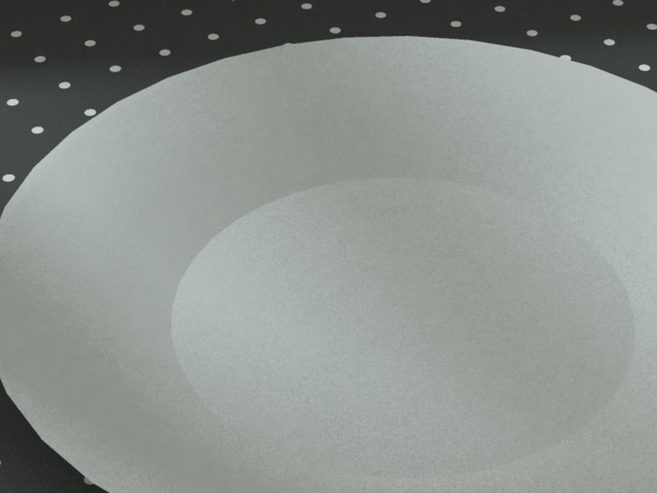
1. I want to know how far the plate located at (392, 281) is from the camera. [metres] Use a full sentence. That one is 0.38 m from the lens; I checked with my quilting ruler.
The distance between the lens and the plate located at (392, 281) is 0.38 m.
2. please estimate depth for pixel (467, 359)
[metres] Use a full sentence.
Pixel (467, 359) has a depth from the camera of 0.362 m.
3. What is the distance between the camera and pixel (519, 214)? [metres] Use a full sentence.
Pixel (519, 214) sits 0.397 m from the camera.
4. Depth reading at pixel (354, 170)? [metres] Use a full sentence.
In camera coordinates, pixel (354, 170) has a depth of 0.407 m.
